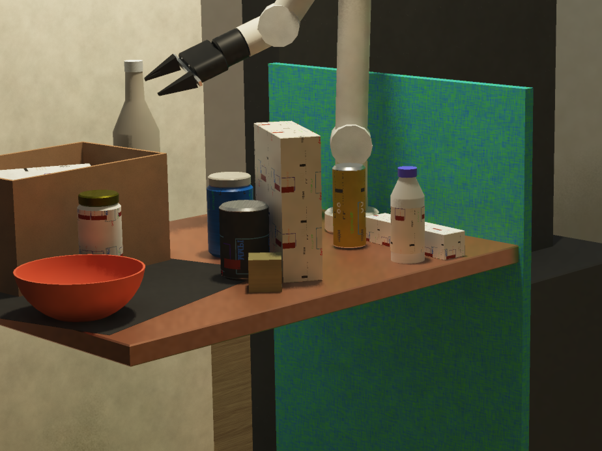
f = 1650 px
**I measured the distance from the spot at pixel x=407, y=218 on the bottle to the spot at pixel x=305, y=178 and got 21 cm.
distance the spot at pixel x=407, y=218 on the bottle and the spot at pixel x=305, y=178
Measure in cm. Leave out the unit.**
21

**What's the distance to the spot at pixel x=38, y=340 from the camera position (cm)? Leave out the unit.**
307

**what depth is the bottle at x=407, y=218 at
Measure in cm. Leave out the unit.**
259

